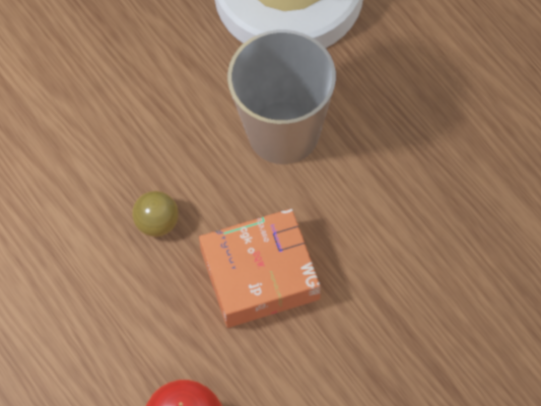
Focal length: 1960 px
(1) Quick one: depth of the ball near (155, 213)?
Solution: Roughly 1.68 m
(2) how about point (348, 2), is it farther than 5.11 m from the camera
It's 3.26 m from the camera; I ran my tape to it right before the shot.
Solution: No
